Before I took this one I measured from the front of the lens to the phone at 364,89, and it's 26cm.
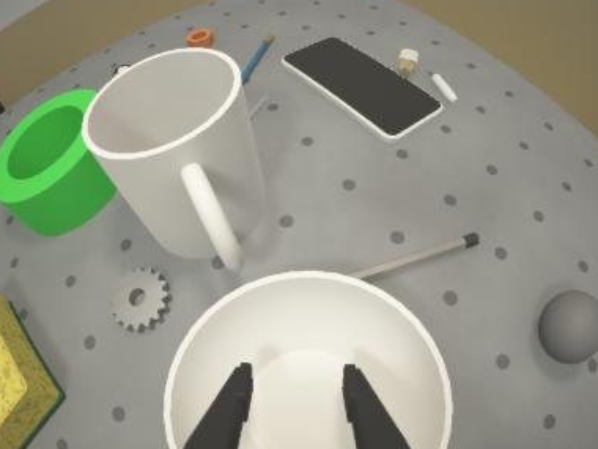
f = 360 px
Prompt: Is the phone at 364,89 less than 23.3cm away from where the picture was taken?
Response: nope

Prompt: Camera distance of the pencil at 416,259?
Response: 18.6cm

